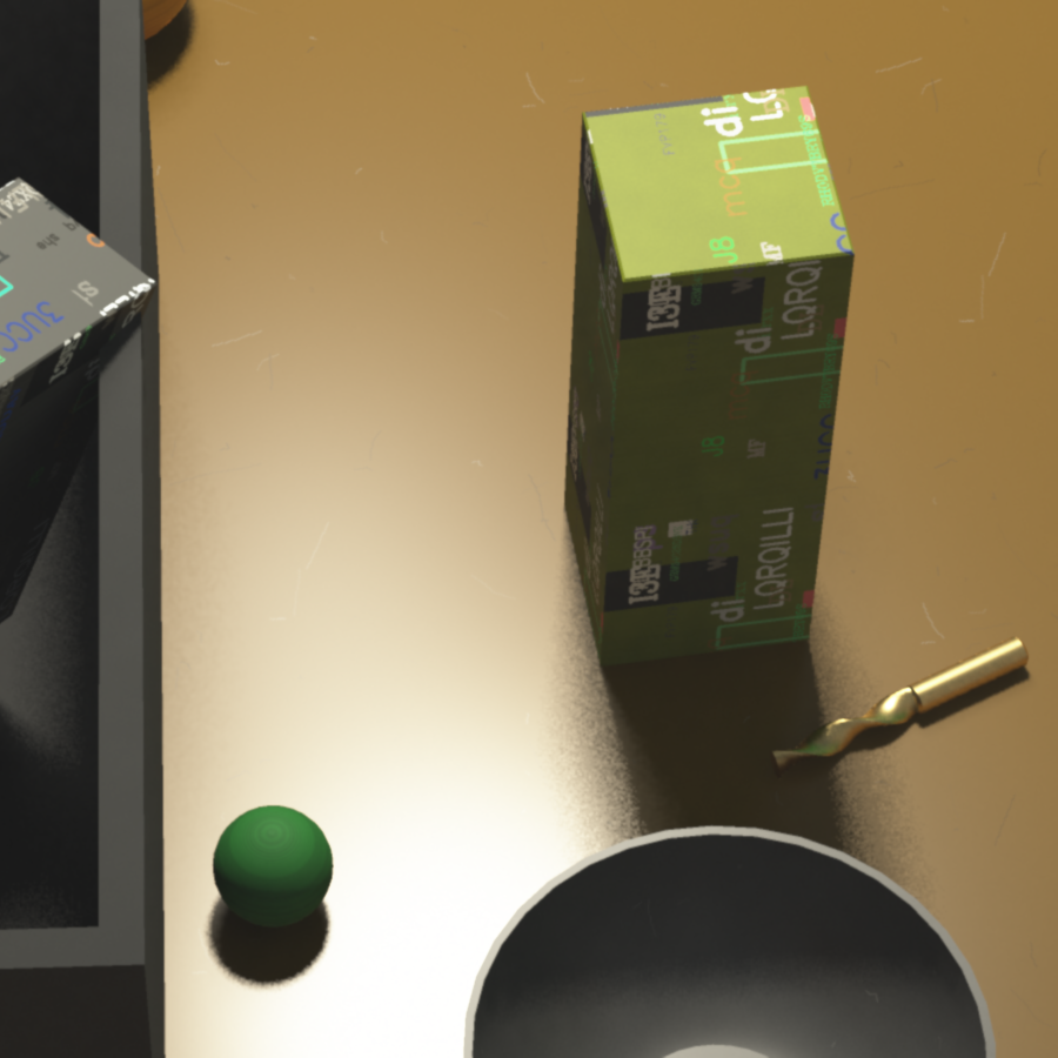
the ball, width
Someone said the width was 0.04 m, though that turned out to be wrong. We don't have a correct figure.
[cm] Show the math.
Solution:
Distance ≈ 156.1 cm
Endpoints: (213, 866), (333, 866)
Span in pixels = 333 - 213 = 120 px
Focal length ≈ 4780 px
True span = distance · span in pixels / focal length = 156.1 · 120 / 4780 = 3.9 cm
